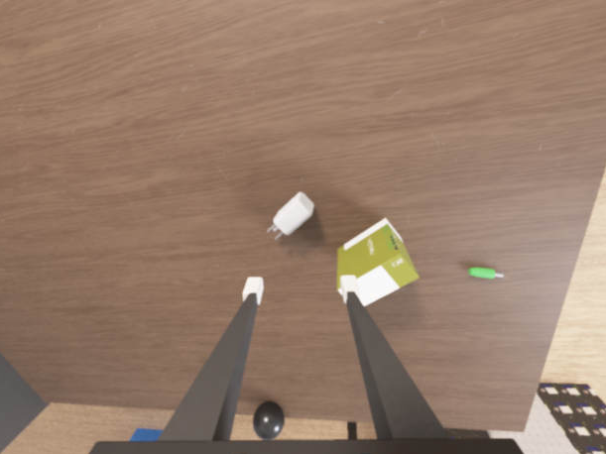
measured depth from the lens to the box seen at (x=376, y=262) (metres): 0.236
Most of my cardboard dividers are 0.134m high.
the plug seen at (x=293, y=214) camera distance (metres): 0.269
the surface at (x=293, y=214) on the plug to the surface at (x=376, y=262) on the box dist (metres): 0.097
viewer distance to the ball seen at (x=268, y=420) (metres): 0.424
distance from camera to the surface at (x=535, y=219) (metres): 0.273
